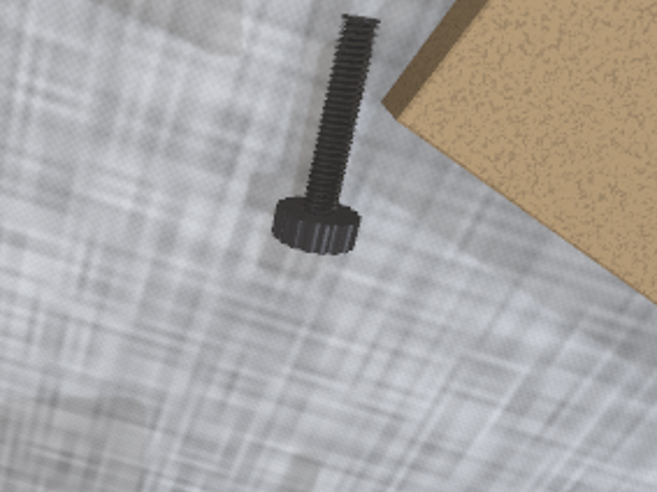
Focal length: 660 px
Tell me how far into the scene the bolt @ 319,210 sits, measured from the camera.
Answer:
About 18.7 cm.
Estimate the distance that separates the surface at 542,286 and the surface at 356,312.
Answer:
About 5.6 cm.
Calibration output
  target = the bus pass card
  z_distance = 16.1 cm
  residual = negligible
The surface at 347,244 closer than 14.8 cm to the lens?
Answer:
No.
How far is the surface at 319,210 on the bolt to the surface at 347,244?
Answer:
About 1.2 cm.
